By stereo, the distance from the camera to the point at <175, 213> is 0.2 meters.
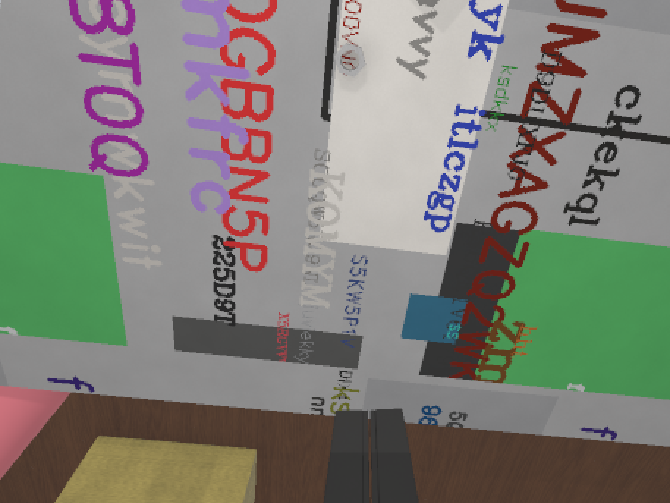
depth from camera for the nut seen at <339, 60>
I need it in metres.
0.16 meters
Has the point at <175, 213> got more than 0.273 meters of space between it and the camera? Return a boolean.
False
